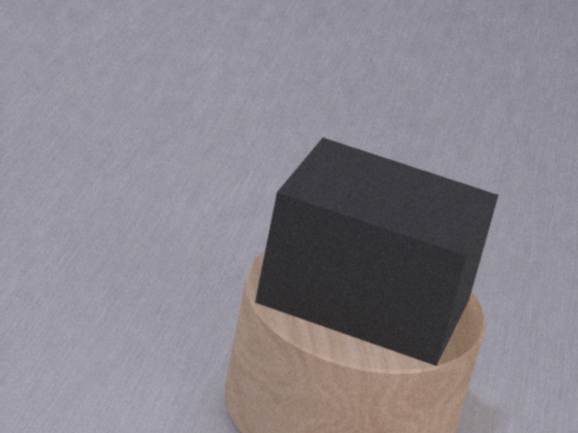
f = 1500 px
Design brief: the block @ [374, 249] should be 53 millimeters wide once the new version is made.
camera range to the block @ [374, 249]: 291 millimeters
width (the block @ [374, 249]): 44 millimeters
